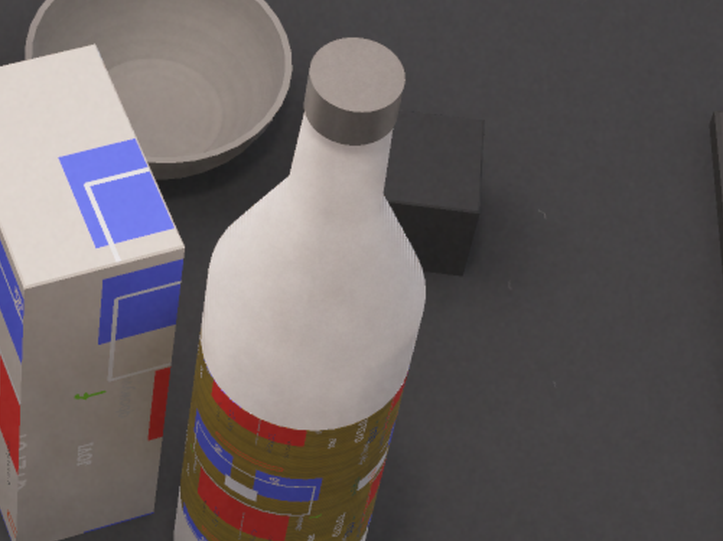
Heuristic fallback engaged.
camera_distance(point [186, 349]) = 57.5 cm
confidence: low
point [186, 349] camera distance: 110.6 cm
